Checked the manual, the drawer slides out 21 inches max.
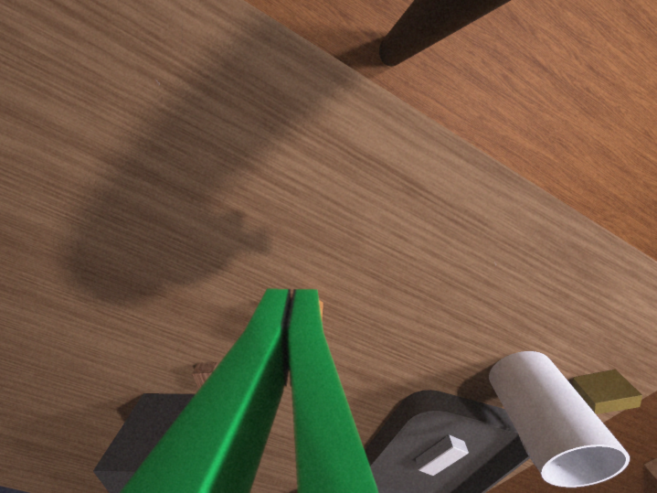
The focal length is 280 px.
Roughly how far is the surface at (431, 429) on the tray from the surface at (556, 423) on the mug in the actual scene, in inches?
7.5
